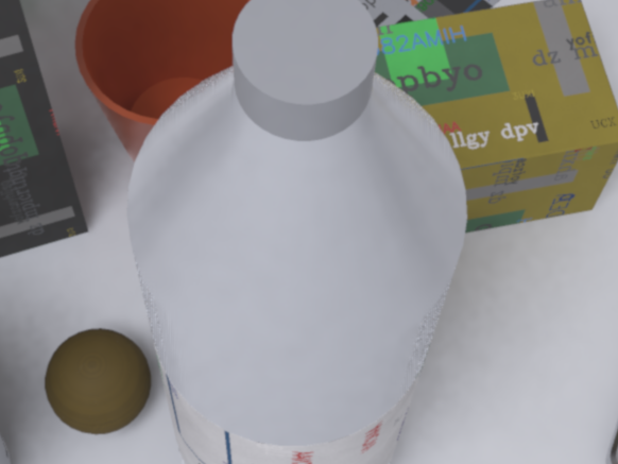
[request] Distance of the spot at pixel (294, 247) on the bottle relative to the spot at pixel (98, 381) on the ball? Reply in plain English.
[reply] 9.4 inches or so.
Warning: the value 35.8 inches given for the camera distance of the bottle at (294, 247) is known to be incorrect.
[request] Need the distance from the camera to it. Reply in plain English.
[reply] Maybe 12.2 inches.
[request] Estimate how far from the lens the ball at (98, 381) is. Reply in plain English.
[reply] Estimated at 20.7 inches.
